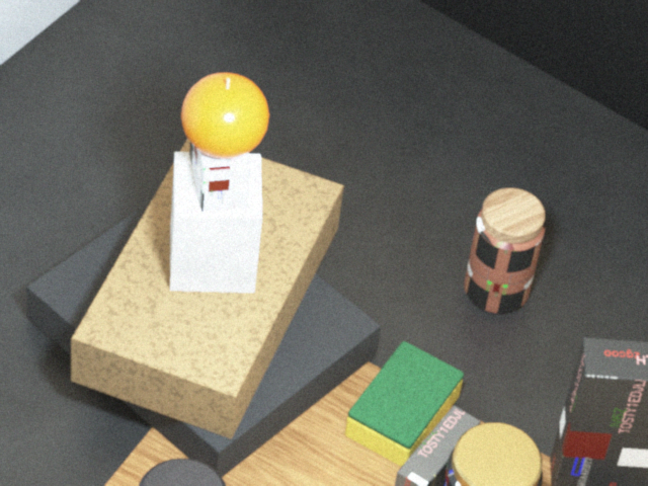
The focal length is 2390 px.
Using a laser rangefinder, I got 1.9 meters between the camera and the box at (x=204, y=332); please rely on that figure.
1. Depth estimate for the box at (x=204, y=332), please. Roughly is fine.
1.9 meters.
